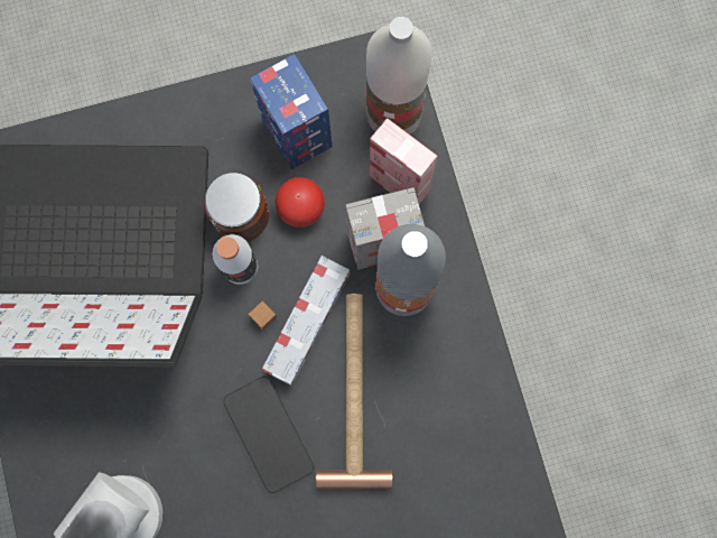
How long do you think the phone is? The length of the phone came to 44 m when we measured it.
Roughly 0.16 m. The 44 m figure must have the wrong number or unit.
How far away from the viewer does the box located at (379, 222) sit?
~1.32 m.
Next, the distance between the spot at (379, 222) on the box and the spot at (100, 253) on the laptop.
~0.46 m.
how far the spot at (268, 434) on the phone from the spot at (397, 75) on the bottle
~0.55 m.
